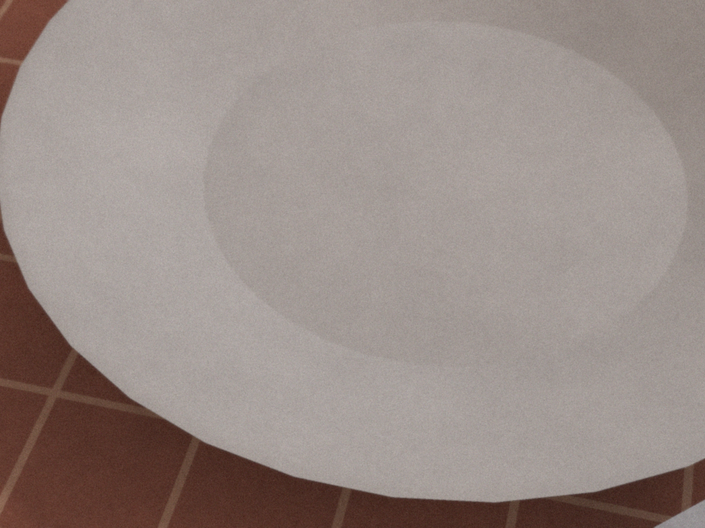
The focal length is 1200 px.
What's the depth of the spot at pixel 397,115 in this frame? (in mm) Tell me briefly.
Approximately 298 millimeters.
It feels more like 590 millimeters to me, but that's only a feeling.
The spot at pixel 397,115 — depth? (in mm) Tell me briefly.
It's about 298 millimeters away.
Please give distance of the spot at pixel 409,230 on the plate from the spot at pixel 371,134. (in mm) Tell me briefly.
Just about 33 millimeters.
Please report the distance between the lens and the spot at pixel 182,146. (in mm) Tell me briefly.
Roughly 287 millimeters.
